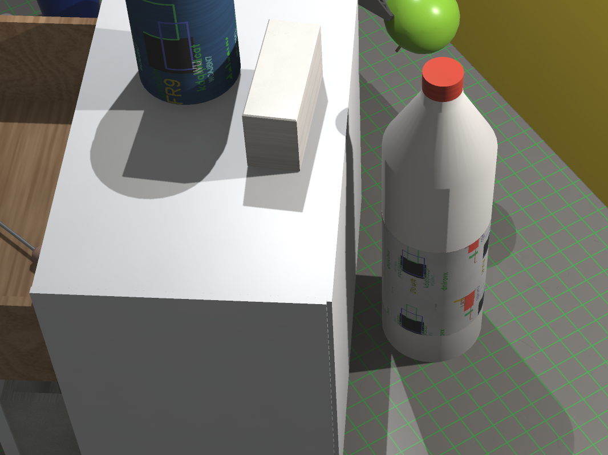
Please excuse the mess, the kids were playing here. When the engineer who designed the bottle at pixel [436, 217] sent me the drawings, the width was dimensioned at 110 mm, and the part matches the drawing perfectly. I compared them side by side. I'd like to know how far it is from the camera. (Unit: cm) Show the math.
True span ≈ 11.0 cm (as stated)
Edge pixels: (381, 209), (491, 209)
Span in the image = 491 - 381 = 110 px
Focal length ≈ 1450 px
Depth = focal length * true span / span in the image = 1450 * 11.0 / 110 = 145.0 cm
